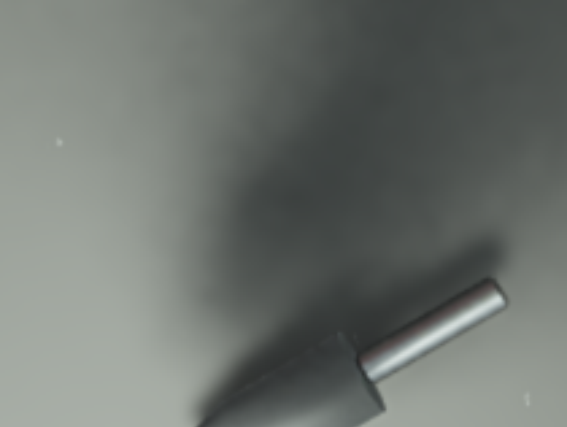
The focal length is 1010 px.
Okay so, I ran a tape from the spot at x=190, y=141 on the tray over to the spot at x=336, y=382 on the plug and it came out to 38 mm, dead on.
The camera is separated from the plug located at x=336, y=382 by 133 mm.
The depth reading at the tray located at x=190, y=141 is 140 mm.
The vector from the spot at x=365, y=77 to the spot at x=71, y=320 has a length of 54 mm.
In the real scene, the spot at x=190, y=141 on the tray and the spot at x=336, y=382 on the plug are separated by 38 mm, point to point.
